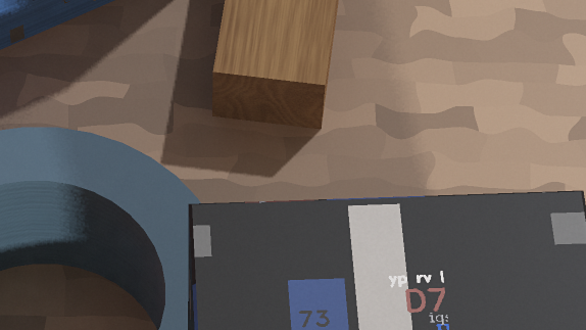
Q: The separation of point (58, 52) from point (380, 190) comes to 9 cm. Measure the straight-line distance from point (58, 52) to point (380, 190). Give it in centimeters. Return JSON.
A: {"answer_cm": 9}
